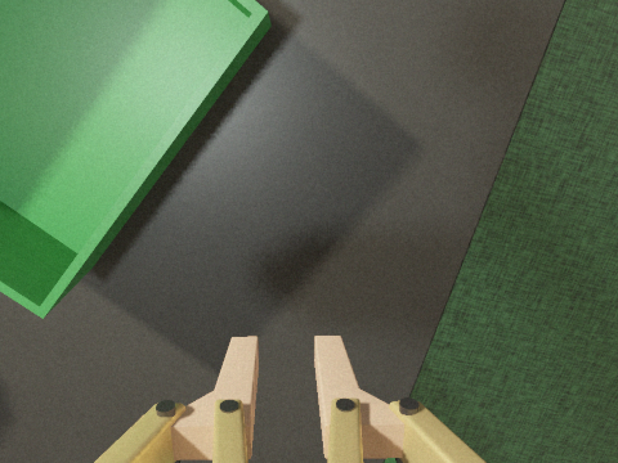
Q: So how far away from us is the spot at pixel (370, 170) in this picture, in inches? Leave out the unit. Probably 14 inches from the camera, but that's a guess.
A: 11
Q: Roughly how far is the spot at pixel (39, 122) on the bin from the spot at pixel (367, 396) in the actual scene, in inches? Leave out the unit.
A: 9
